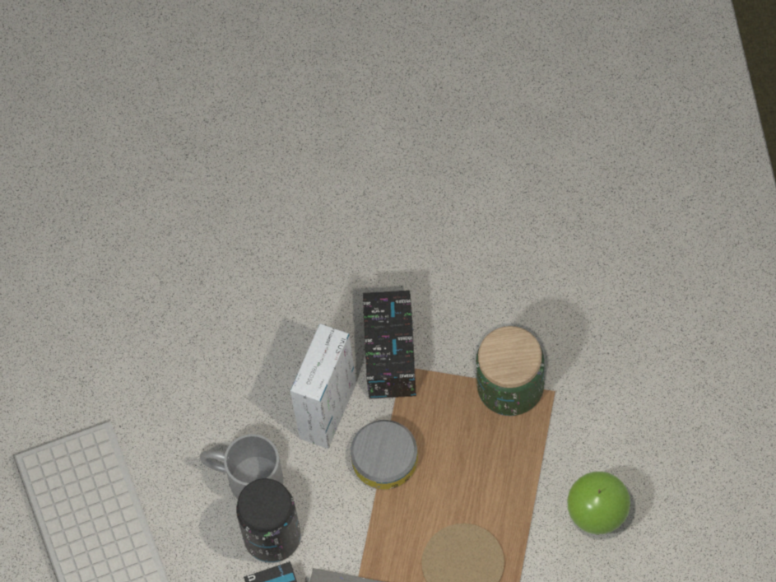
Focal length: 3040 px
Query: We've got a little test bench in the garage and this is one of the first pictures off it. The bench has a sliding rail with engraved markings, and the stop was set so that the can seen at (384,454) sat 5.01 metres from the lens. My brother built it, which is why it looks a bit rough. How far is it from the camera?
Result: 5.01 metres
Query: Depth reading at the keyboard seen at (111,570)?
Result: 4.96 metres
